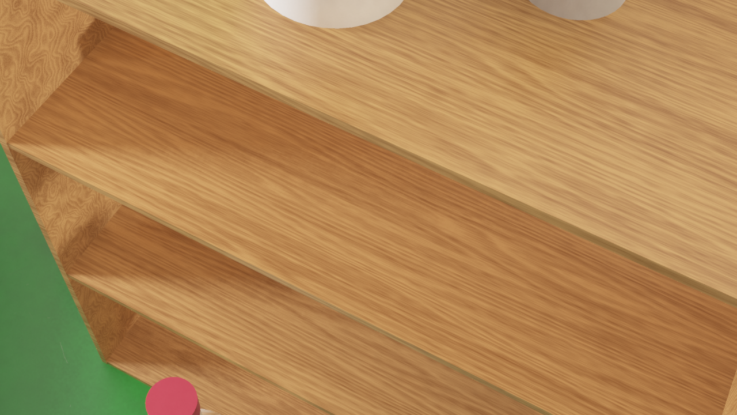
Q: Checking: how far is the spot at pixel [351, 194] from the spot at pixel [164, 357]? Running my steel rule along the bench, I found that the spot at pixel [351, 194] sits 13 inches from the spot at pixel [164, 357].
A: 13 inches
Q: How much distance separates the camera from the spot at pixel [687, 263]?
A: Approximately 12.4 inches
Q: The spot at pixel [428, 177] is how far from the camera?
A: Approximately 20.1 inches
